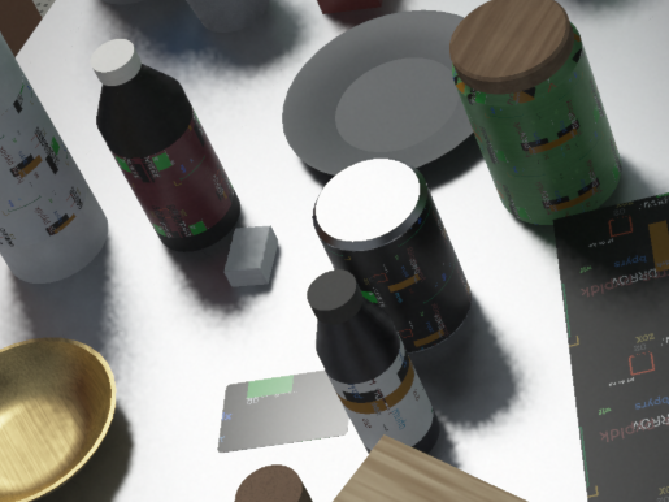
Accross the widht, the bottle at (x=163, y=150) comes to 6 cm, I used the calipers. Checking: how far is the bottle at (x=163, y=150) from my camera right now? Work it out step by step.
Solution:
True size = 6.0 cm (from the question)
Edges: (118, 165), (199, 122)
Size in the image = √((199 − 118)² + (165 − 122)²) = 92 px
Focal length ≈ 2250 px
Distance = focal length × true size ÷ size in the image = 2250 × 6.0 ÷ 92 = 146.7 cm
